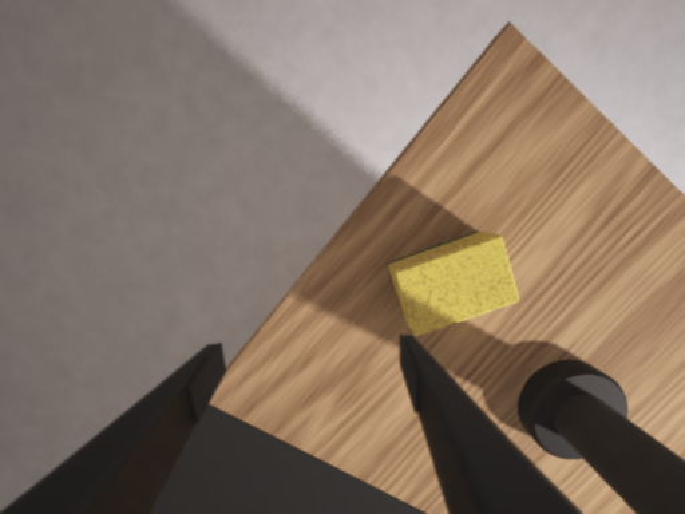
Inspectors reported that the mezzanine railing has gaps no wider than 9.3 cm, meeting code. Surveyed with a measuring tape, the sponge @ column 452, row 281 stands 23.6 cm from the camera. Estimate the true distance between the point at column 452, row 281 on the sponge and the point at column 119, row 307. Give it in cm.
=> 134.2
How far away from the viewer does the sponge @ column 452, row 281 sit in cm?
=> 23.6
